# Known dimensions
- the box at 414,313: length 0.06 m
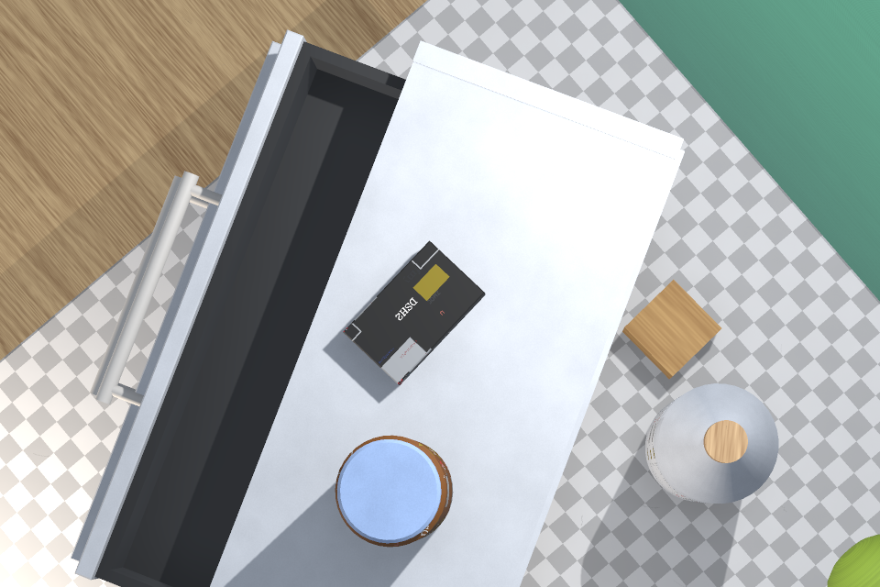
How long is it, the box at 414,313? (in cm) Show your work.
Real size = 6.0 cm (given)
So the length is 6.0 cm.
